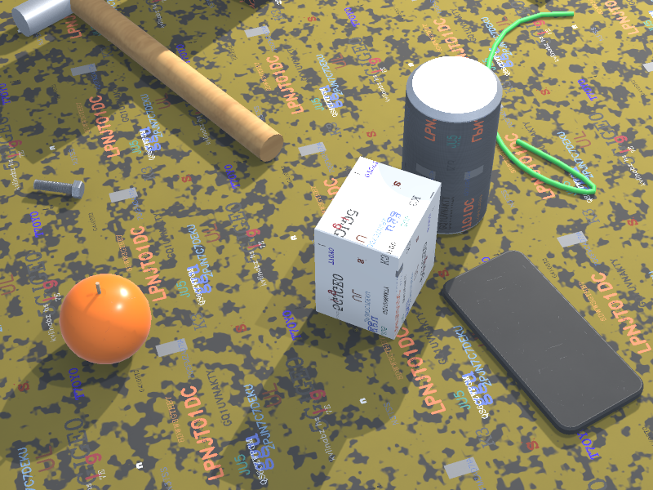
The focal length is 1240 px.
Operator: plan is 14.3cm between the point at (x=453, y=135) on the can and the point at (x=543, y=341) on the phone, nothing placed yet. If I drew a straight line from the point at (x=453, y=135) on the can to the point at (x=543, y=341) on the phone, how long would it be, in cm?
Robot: 15.3 cm
